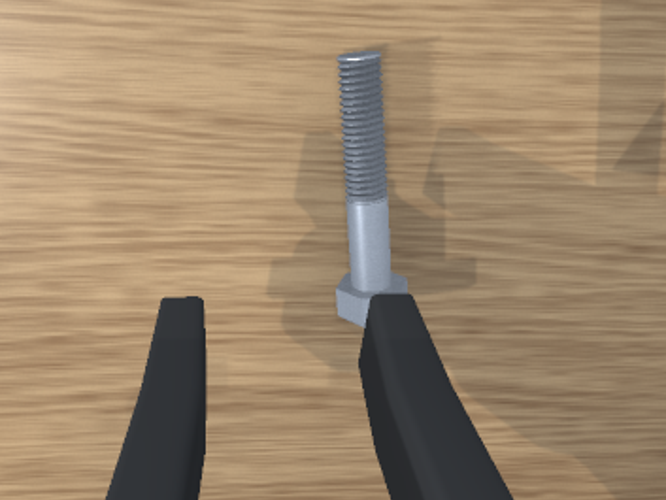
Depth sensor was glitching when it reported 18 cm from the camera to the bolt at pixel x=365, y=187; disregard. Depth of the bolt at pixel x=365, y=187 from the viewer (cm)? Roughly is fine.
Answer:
Measured from the camera, the bolt at pixel x=365, y=187 is 19 cm away.
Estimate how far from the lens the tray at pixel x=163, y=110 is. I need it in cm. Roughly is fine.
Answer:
In camera coordinates, the tray at pixel x=163, y=110 has a depth of 18 cm.
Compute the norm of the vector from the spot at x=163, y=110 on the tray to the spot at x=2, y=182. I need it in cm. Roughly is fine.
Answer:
The vector from the spot at x=163, y=110 on the tray to the spot at x=2, y=182 has a length of 5 cm.
